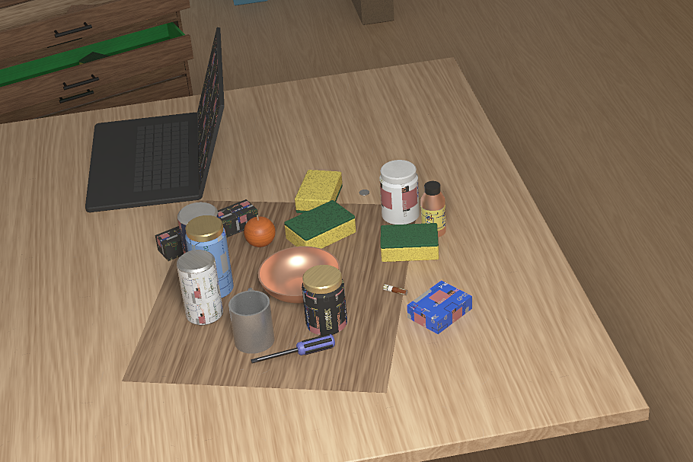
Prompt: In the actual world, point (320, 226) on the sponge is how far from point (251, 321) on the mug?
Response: 1.1 ft

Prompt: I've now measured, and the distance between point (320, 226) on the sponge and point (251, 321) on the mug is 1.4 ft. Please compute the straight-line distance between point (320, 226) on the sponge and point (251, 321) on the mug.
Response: 1.4 ft

